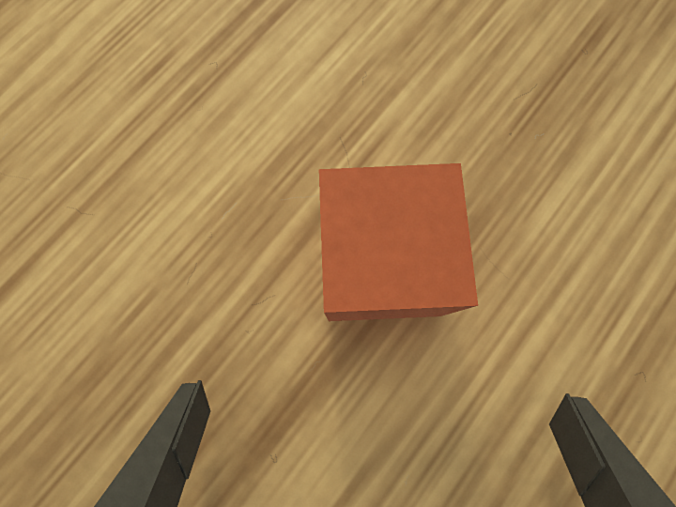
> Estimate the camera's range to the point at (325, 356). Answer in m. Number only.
0.138
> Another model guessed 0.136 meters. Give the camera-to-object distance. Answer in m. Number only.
0.138
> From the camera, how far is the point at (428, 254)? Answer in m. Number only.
0.105
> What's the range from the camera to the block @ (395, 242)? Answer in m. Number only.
0.106
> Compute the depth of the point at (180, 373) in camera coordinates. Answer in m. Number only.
0.137
